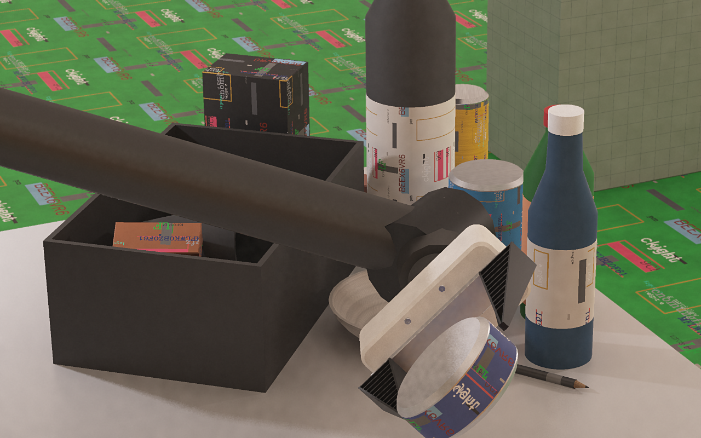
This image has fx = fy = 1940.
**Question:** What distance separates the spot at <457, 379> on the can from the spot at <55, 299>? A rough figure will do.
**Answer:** 2 feet

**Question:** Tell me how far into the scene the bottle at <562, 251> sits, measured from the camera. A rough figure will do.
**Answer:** 5 feet

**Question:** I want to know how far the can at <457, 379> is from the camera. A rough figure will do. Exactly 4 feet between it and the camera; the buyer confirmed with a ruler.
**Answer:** 4 feet

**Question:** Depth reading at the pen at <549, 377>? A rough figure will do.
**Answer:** 5 feet

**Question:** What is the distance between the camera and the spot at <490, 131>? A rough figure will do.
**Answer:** 14 feet

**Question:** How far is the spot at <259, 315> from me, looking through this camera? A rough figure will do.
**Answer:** 5 feet

